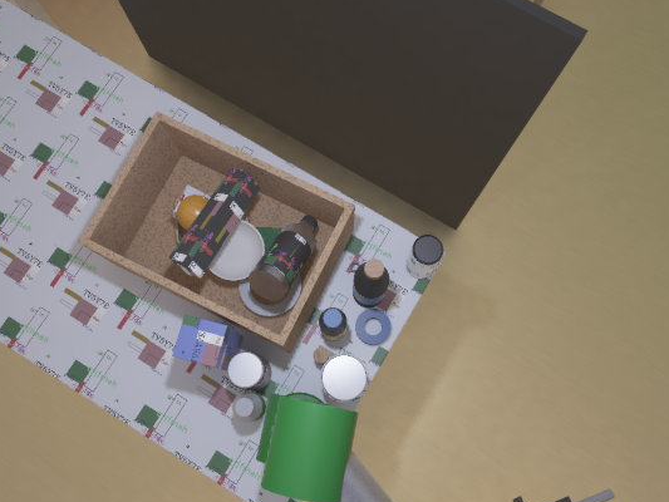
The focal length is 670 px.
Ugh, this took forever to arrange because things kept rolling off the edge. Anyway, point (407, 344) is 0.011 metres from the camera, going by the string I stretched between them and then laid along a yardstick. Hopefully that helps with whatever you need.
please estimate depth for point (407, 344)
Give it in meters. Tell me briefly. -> About 2.12 metres, going by the photo. Is 0.011 metres a typo?
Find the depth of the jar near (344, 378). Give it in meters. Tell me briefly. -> 1.13 metres from the camera.
